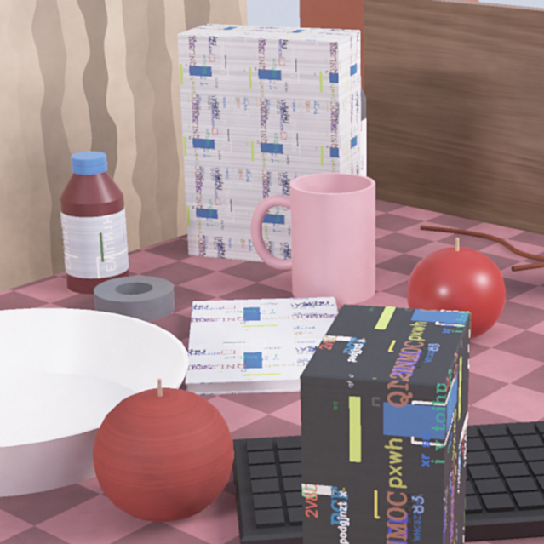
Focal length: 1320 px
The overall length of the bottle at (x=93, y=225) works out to 4.6 inches.
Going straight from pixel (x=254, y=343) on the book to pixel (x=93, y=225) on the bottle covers 8.4 inches.
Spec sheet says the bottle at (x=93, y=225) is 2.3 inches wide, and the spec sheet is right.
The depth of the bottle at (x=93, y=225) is 48.7 inches.
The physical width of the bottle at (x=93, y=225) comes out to 2.3 inches.
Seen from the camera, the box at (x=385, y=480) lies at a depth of 24.9 inches.
